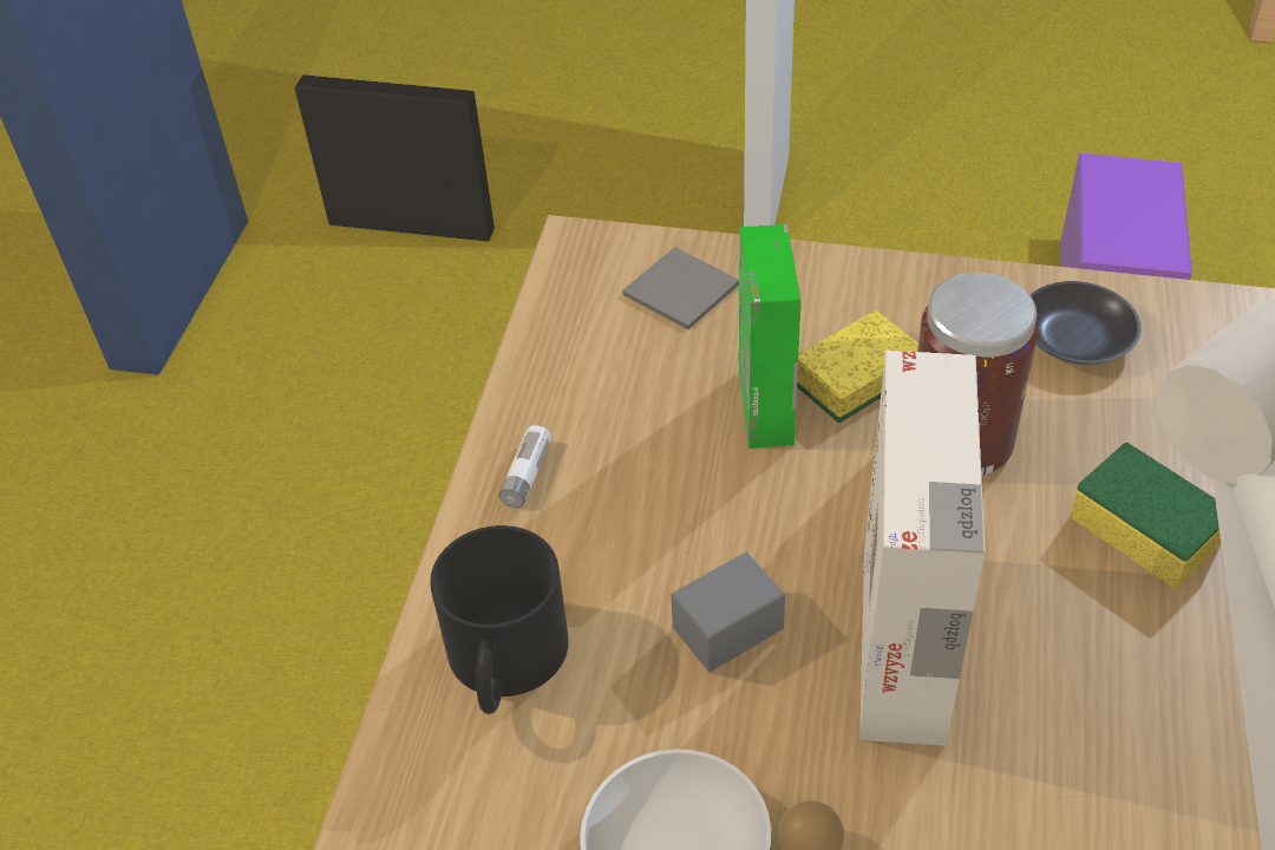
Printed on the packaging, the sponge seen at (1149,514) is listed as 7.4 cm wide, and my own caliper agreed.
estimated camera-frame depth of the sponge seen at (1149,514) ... 111.3 cm
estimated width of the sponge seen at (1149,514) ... 7.4 cm
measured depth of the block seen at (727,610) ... 104.3 cm
